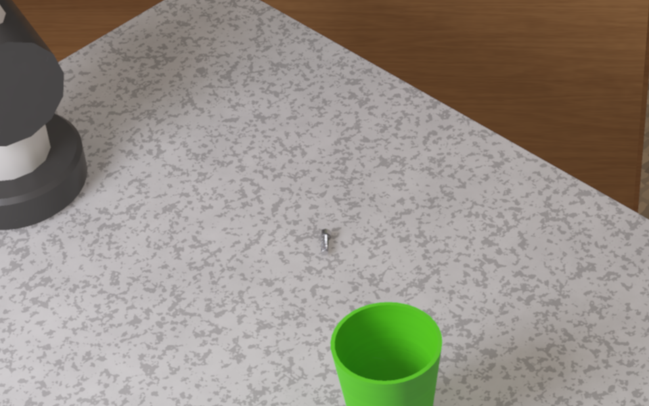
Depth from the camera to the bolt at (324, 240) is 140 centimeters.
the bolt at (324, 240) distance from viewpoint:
140 centimeters
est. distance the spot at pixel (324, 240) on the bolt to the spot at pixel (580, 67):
67 centimeters
